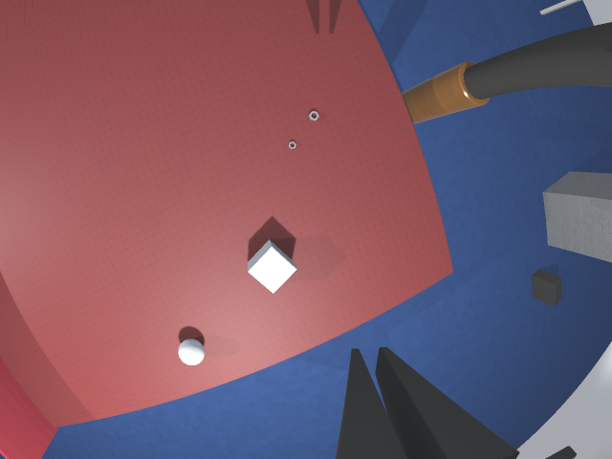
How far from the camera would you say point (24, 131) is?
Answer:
approx. 30.2 centimeters
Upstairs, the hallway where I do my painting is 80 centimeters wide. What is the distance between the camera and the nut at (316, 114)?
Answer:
approx. 39.9 centimeters
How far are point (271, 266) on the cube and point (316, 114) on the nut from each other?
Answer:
approx. 22.7 centimeters
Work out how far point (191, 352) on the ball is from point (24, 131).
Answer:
approx. 47.5 centimeters
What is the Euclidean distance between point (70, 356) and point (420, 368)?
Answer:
approx. 182.4 centimeters
